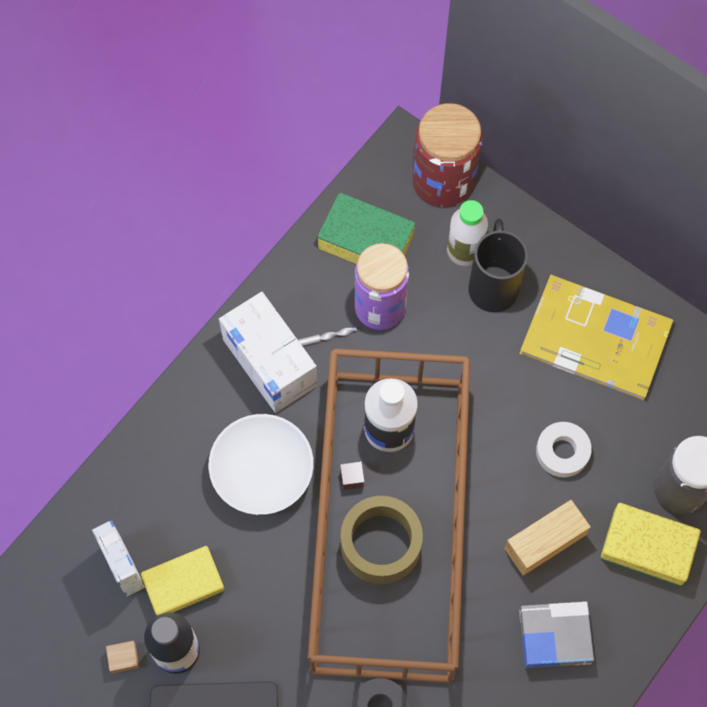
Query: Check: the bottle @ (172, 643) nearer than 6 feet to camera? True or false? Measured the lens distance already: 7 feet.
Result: False
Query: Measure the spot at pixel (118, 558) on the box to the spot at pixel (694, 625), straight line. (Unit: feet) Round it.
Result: I get 4 feet.
